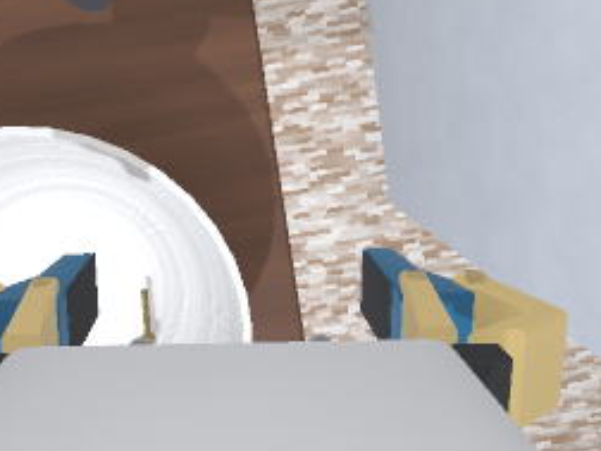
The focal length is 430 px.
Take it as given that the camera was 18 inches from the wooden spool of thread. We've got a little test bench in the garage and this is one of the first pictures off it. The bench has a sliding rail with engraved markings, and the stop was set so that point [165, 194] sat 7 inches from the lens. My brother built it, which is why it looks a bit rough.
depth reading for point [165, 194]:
7 inches
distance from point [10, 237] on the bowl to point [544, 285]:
22 inches
